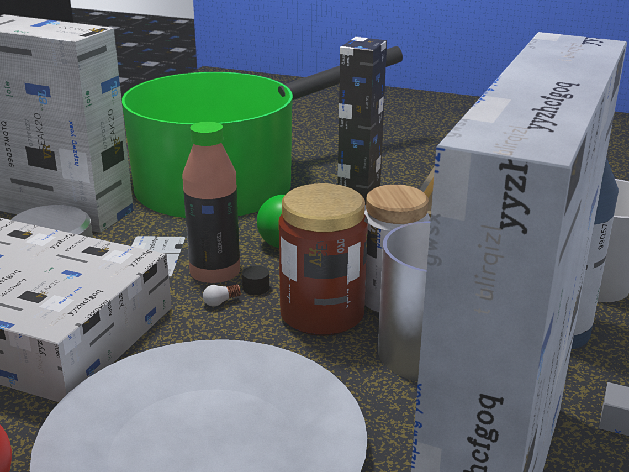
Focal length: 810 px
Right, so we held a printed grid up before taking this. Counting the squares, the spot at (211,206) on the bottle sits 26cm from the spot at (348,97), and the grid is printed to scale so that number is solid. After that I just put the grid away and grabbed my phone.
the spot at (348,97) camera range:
107.5cm
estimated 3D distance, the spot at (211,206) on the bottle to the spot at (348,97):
26cm
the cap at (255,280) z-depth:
95.4cm
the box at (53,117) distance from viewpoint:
104.8cm
